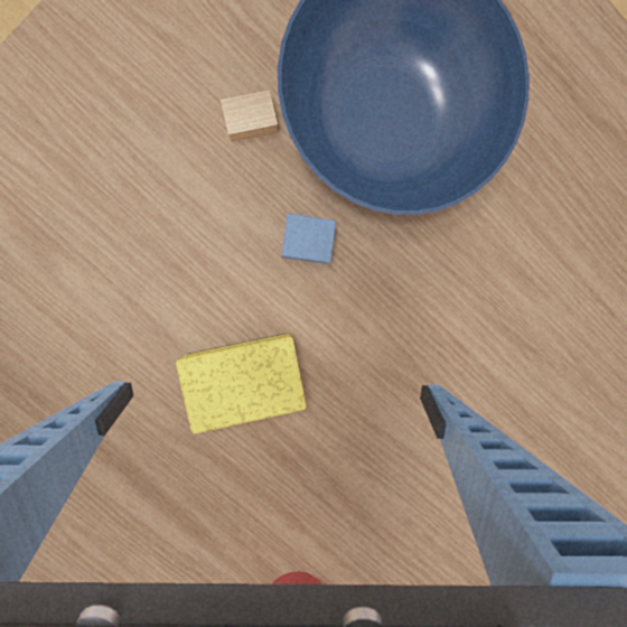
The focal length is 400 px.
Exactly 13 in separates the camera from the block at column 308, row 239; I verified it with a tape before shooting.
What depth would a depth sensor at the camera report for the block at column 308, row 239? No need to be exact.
13 in
